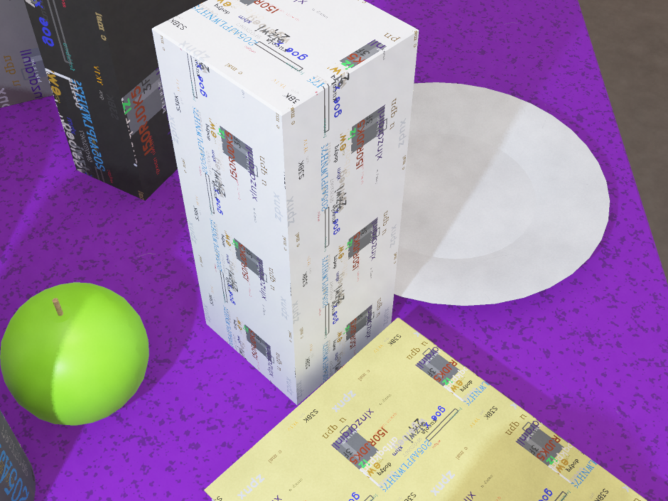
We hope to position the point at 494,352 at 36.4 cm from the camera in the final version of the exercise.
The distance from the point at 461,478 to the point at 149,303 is 19.7 cm.
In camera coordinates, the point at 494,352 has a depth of 44.3 cm.
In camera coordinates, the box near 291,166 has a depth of 30.1 cm.
